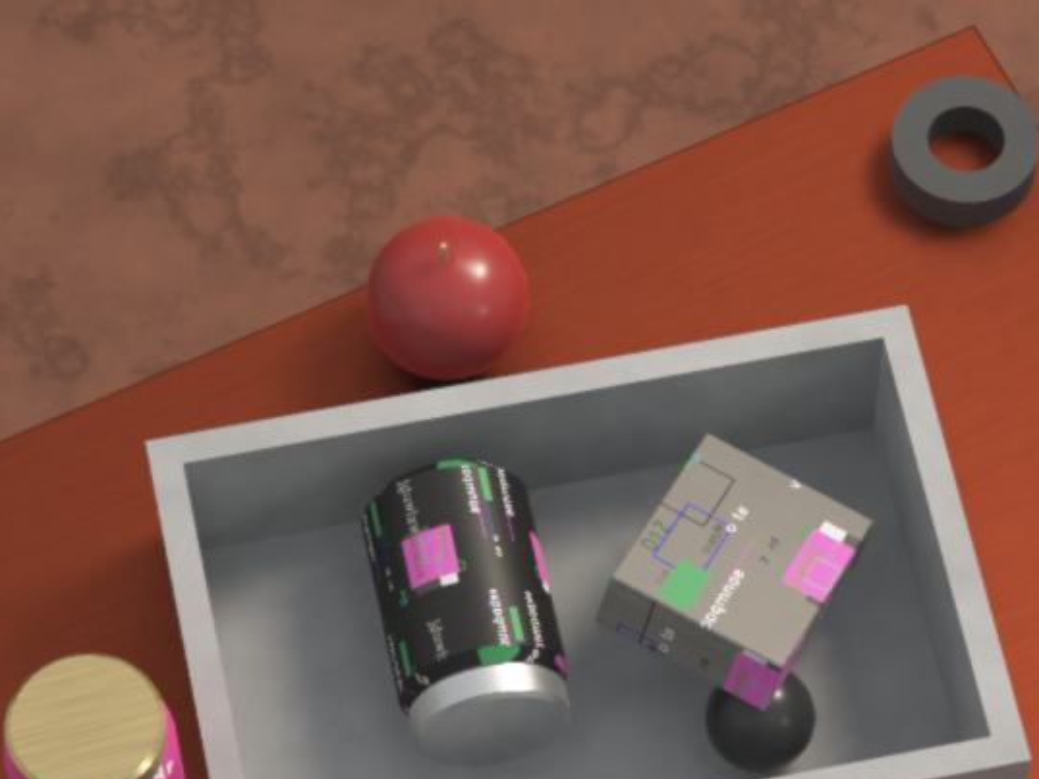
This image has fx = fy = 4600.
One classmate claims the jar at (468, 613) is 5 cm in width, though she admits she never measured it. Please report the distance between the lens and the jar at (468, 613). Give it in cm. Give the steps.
Real size: about 6.4 cm
Edges: (384, 631), (548, 594)
Apparent size = sqrt((548 - 384)^2 + (631 - 594)^2) = 168 px
Depth = focal length * real size / apparent size = 4600 * 6.4 / 168 = 175.2 cm
